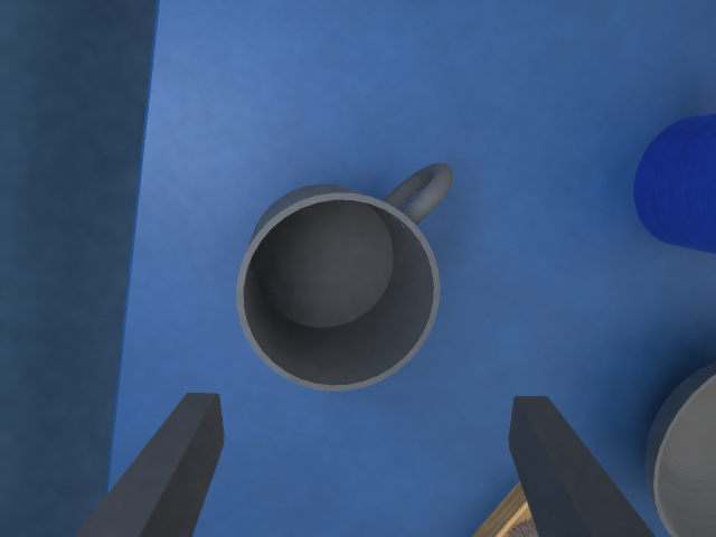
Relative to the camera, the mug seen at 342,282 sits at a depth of 30.6 centimeters.
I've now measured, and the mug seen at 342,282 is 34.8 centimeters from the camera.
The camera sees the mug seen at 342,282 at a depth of 34.8 centimeters.
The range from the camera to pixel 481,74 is 33.8 centimeters.
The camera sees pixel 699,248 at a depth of 34.9 centimeters.
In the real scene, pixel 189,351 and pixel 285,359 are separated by 10.9 centimeters, point to point.
